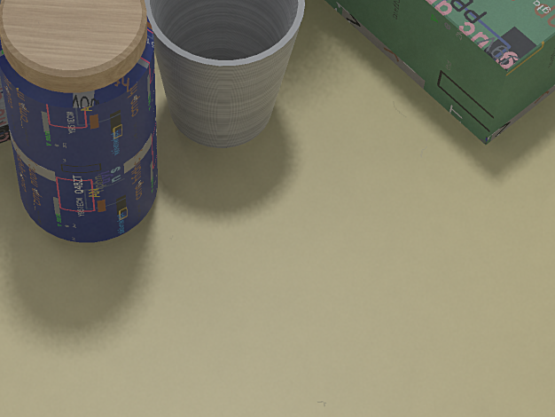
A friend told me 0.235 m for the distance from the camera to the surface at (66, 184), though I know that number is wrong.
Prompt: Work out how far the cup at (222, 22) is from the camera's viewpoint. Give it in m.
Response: The depth of the cup at (222, 22) is 0.8 m.

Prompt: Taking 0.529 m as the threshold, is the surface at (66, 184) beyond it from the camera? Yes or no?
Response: Yes.

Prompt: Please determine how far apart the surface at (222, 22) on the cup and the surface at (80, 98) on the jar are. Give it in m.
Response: Straight-line distance, the surface at (222, 22) on the cup to the surface at (80, 98) on the jar: 0.15 m.

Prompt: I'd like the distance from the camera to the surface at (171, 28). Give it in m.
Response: The surface at (171, 28) is at a depth of 0.782 m.

